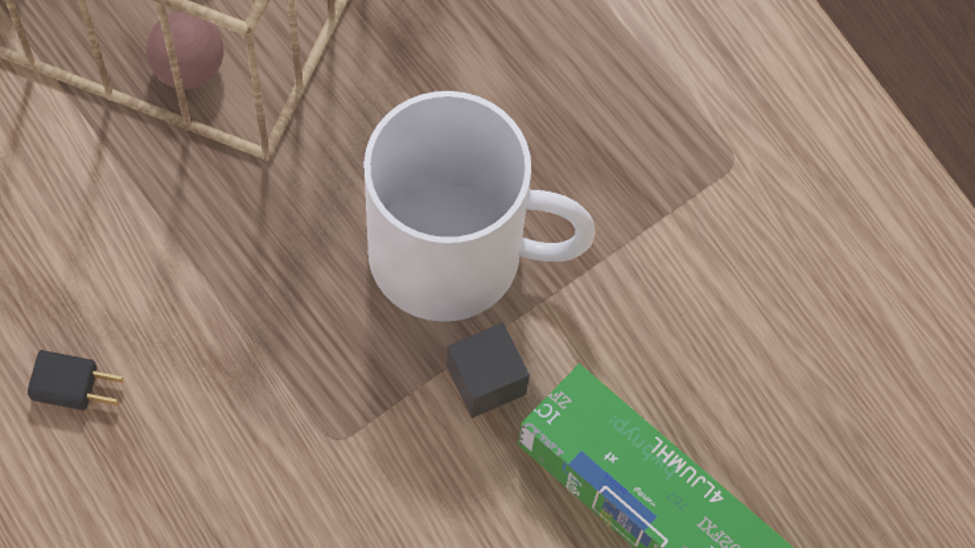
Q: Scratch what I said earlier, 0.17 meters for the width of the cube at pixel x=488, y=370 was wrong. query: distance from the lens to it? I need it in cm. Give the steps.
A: Physical size ≈ 3.5 cm
Edges: (456, 384), (518, 355)
Size in the image = √((518 - 456)² + (384 - 355)²) = 68 px
Focal length ≈ 2040 px
Depth = focal length · physical size / size in the image = 2040 · 3.5 / 68 = 105.0 cm
